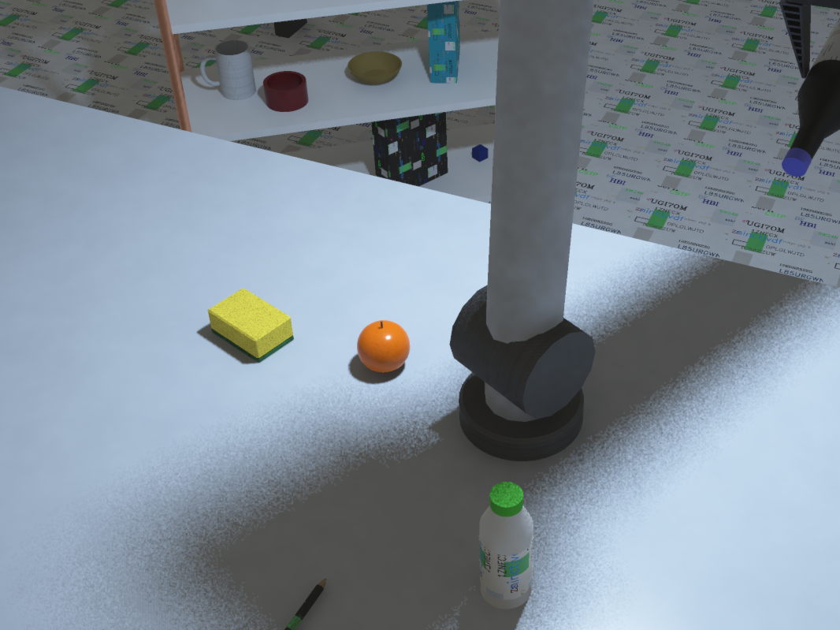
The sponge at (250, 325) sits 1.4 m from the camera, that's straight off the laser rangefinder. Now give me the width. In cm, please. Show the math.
Distance = 140.0 cm (your figure)
Edge pixels: (236, 347), (265, 302)
Span in pixels = √((265 - 236)² + (347 - 302)²) = 54 px
Focal length ≈ 1170 px
True span = distance × span in pixels / focal length = 140.0 × 54 / 1170 = 6.5 cm
